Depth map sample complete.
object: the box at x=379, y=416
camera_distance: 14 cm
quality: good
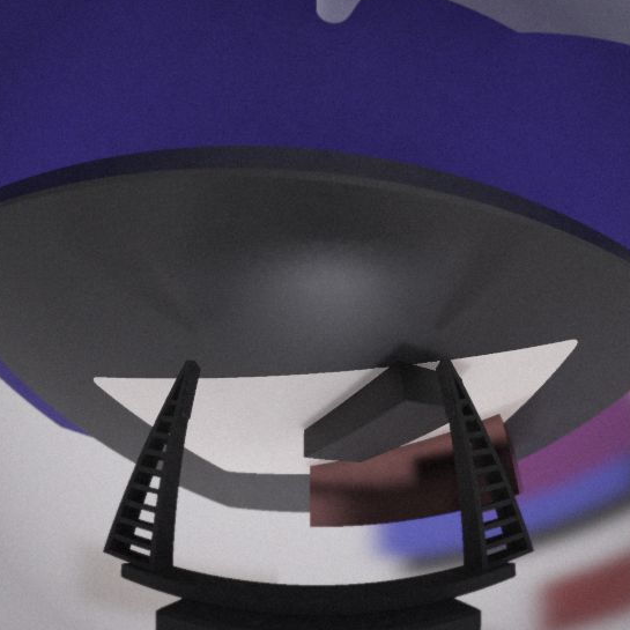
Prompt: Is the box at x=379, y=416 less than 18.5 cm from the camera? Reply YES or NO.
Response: YES

